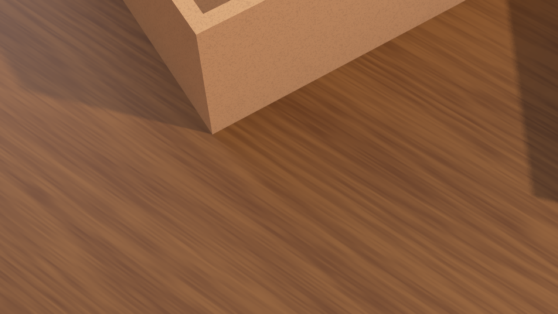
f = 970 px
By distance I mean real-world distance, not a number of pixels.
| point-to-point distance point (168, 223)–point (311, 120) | 12.5 cm |
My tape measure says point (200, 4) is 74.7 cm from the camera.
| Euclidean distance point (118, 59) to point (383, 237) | 24.1 cm |
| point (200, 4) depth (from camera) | 74.7 cm |
